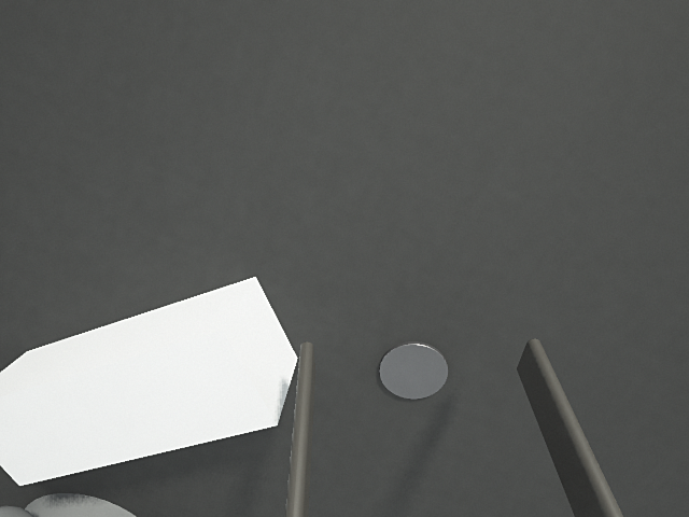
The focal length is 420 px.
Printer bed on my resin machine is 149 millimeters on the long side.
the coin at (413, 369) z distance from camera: 155 millimeters
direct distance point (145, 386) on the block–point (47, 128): 86 millimeters
